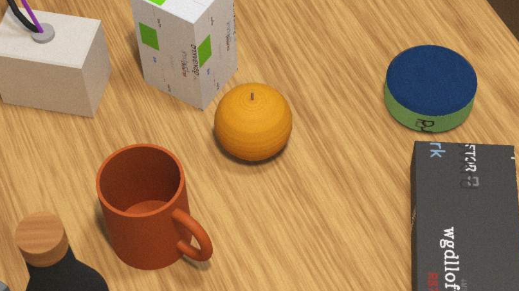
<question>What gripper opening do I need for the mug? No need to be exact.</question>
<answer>About 0.07 m.</answer>
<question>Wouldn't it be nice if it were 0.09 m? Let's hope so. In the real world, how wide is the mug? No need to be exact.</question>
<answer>About 0.07 m.</answer>
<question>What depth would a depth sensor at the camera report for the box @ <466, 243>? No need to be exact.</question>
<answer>About 0.85 m.</answer>
